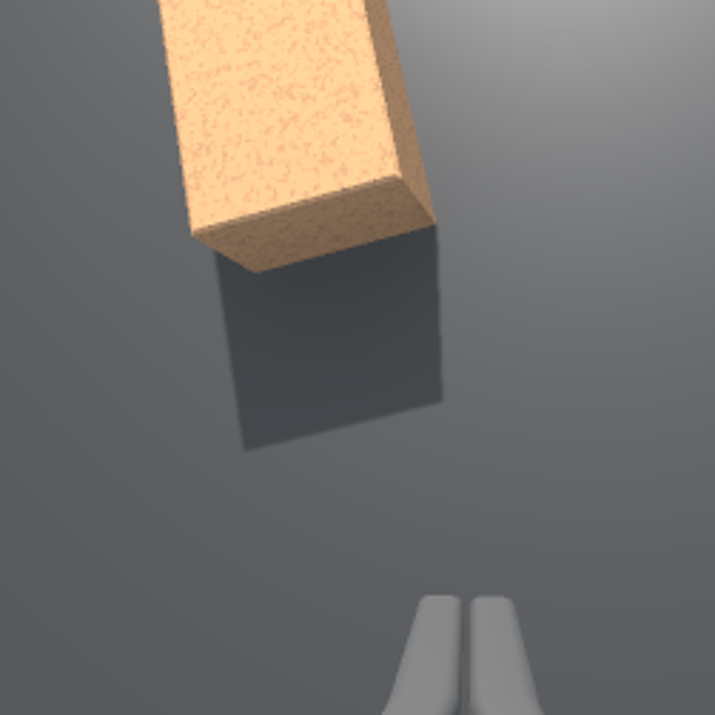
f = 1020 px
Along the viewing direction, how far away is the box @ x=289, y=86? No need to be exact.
19 cm
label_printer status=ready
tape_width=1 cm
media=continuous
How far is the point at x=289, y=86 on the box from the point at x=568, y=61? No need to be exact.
6 cm
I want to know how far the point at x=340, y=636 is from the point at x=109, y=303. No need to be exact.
9 cm
